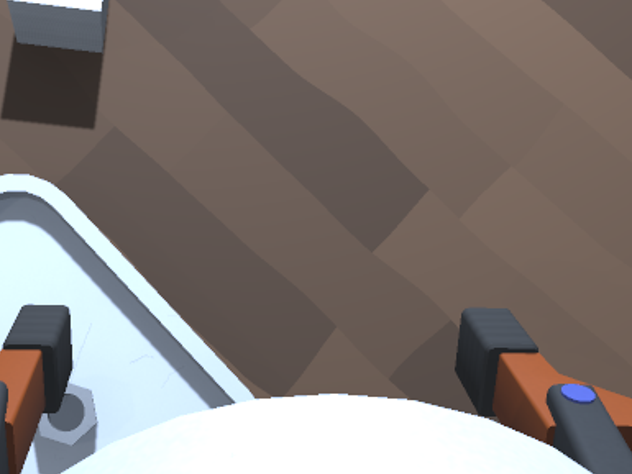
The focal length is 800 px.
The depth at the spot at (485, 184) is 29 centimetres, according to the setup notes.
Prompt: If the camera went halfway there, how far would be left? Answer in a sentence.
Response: That would be 14.5 centimetres.

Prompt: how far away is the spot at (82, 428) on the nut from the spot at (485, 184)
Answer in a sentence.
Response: Between the spot at (82, 428) on the nut and the spot at (485, 184), the distance is 15.9 centimetres.

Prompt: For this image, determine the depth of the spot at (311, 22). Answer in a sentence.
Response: The z-distance from the camera to the spot at (311, 22) is 28.9 centimetres.

